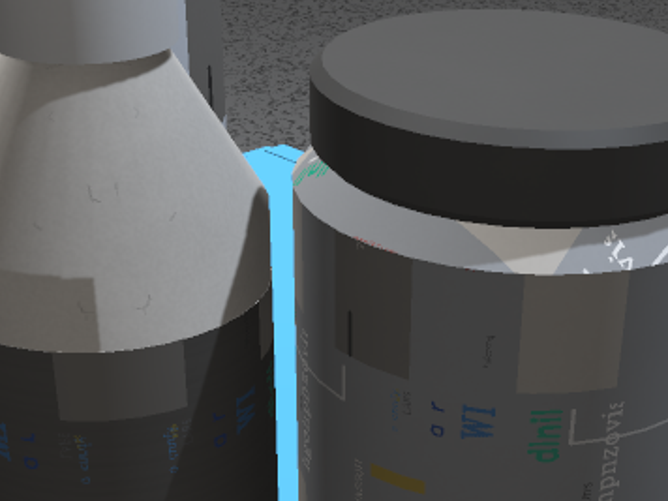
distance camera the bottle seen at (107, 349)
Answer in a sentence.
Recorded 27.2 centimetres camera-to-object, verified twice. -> The bottle seen at (107, 349) is at a depth of 27.2 centimetres.
